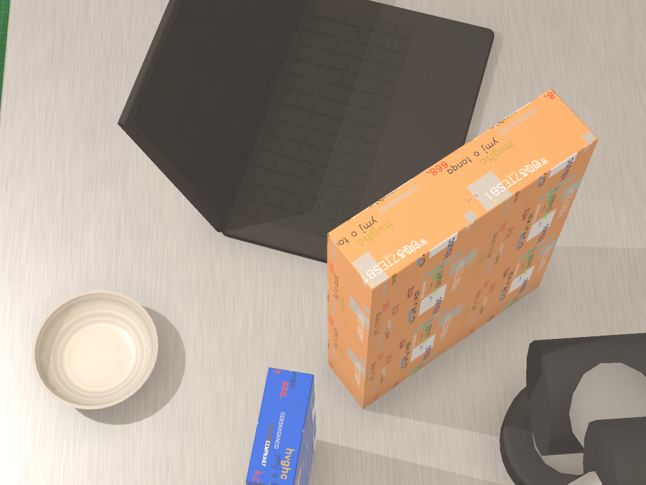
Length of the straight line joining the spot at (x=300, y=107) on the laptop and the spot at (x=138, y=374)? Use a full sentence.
Between the spot at (x=300, y=107) on the laptop and the spot at (x=138, y=374), the distance is 0.323 meters.
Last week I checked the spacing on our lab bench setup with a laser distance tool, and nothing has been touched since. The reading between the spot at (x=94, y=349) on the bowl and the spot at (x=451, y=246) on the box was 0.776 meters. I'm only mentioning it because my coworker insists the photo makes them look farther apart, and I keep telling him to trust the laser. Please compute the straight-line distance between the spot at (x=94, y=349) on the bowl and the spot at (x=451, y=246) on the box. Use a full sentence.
Between the spot at (x=94, y=349) on the bowl and the spot at (x=451, y=246) on the box, the distance is 0.776 meters.
